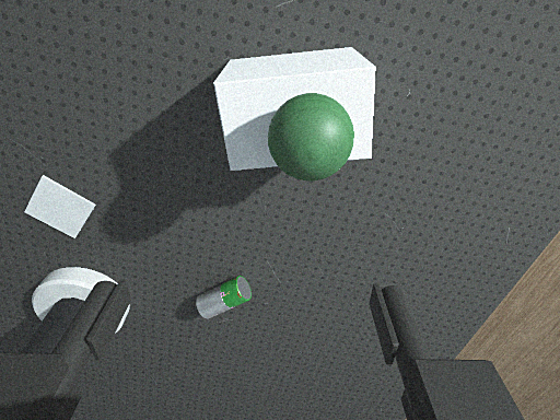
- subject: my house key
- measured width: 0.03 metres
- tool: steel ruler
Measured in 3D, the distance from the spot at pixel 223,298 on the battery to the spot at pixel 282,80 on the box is 0.224 metres.
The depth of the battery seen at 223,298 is 0.333 metres.
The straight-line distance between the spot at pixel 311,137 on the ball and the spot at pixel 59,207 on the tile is 0.259 metres.
